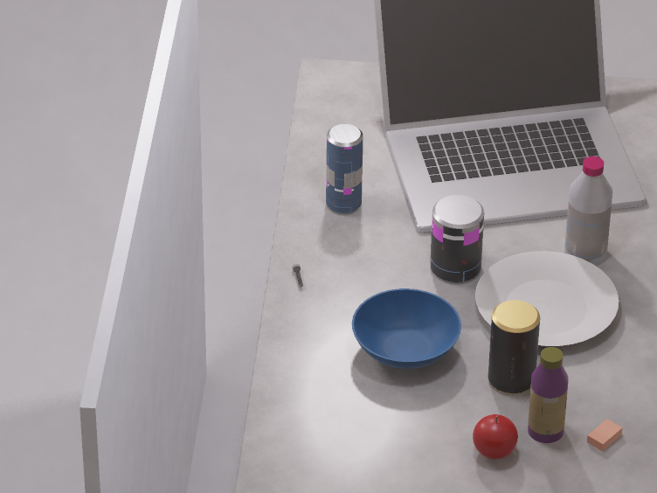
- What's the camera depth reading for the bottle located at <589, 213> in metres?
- 4.14 m
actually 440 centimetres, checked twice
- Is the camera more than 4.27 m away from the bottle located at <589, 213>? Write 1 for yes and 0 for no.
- 1
